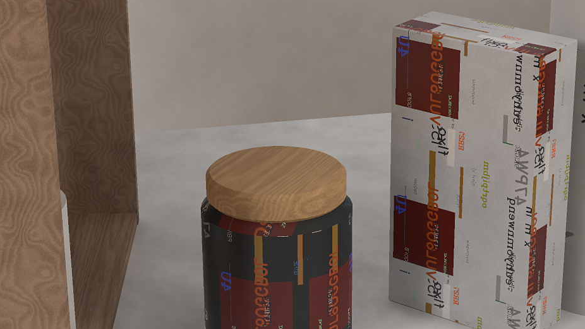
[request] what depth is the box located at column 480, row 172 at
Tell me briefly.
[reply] The camera is separated from the box located at column 480, row 172 by 82.6 cm.
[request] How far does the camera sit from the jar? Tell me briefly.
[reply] The z-distance from the camera to the jar is 79 cm.
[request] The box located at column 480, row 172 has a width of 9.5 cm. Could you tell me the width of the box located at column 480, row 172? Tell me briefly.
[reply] Measured across, the box located at column 480, row 172 comes to 9.5 cm.
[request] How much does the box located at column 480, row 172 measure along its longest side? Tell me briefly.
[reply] Along its longest axis, the box located at column 480, row 172 measures 16.3 cm.
